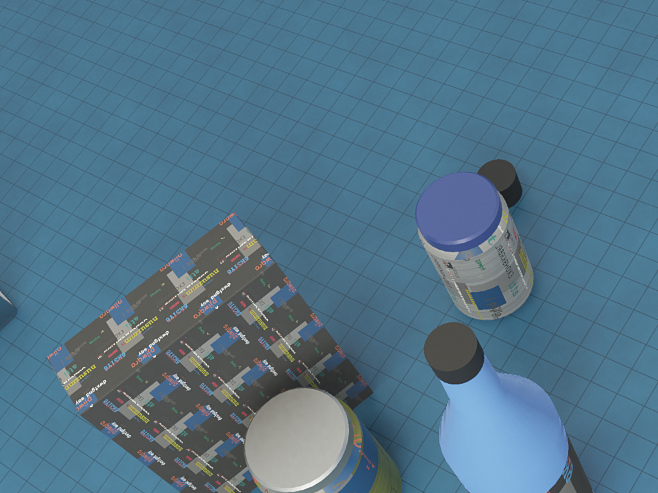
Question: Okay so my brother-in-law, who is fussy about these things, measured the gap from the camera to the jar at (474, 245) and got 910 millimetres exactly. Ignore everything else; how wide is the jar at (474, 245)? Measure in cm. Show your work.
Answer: Distance from the camera = 91.0 cm (as stated)
Opposite edges: (434, 266), (514, 225)
Size in the image = √((514 − 434)² + (266 − 225)²) = 90 px
Focal length ≈ 1160 px
Real size = distance from the camera × size in the image ÷ focal length = 91.0 × 90 ÷ 1160 = 7.1 cm
